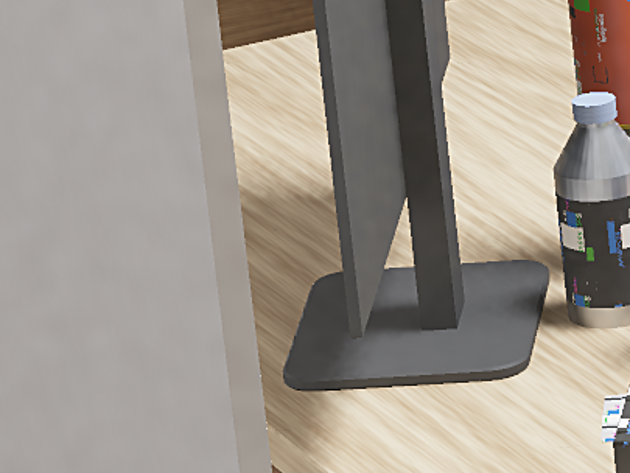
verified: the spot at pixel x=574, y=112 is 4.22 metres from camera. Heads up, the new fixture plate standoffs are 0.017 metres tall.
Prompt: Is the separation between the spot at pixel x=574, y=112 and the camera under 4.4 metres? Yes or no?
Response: yes

